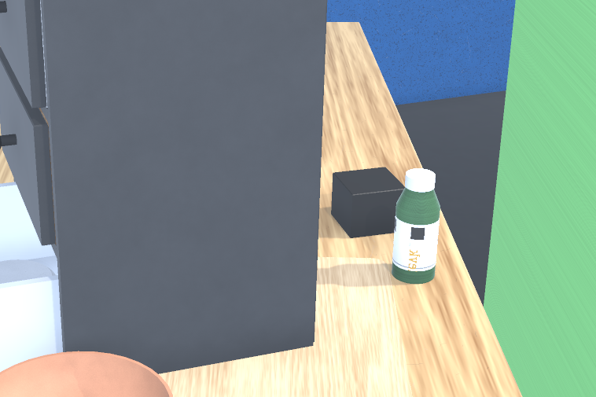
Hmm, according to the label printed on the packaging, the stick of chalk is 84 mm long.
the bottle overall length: 121 mm
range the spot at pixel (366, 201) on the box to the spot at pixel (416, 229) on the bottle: 115 mm
